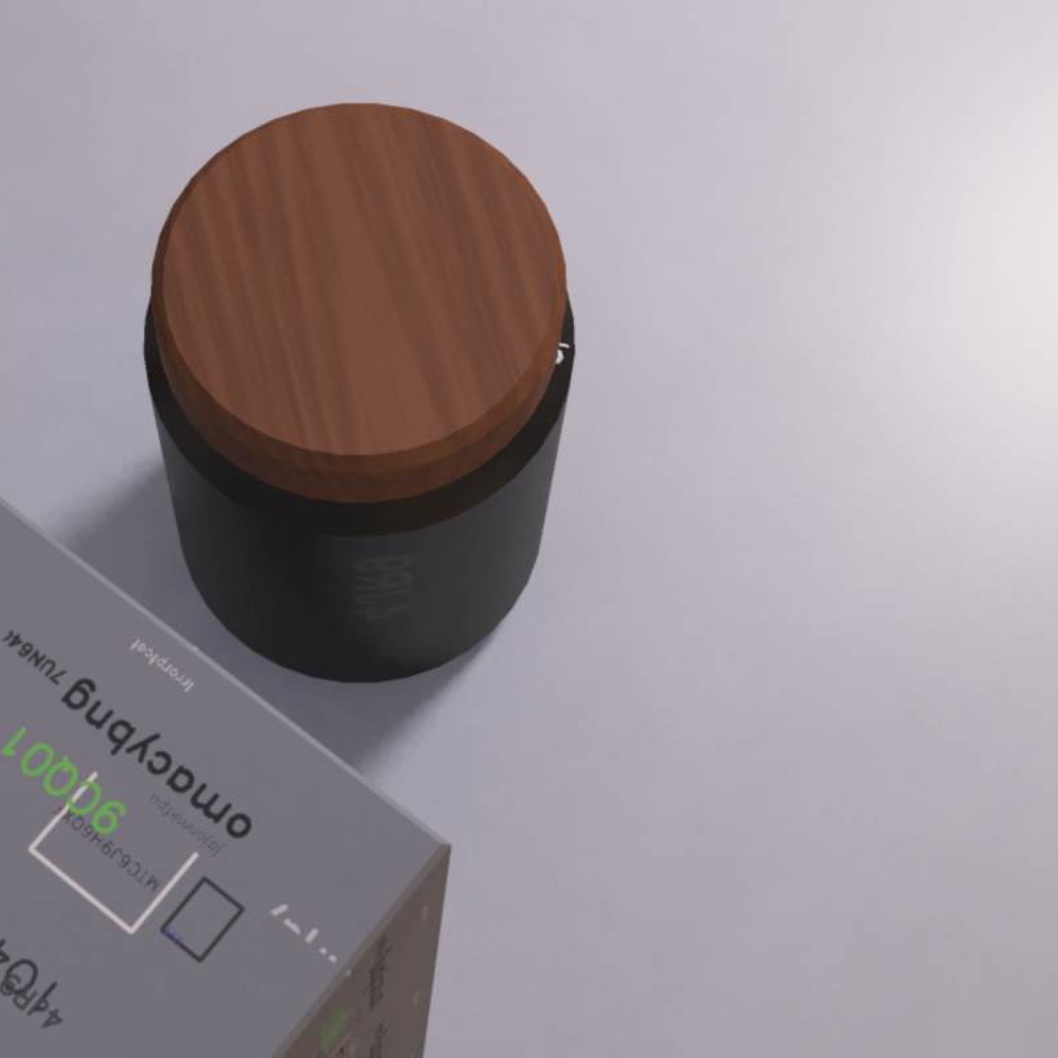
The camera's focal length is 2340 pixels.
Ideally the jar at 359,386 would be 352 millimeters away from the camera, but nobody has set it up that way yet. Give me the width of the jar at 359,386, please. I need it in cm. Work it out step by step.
Depth: about 35.9 cm
Endpoints: (156, 424), (573, 359)
Apparent size = sqrt((573 - 156)^2 + (424 - 359)^2) = 422 px
Physical size = depth * apparent size / focal length = 35.9 * 422 / 2340 = 6.5 cm
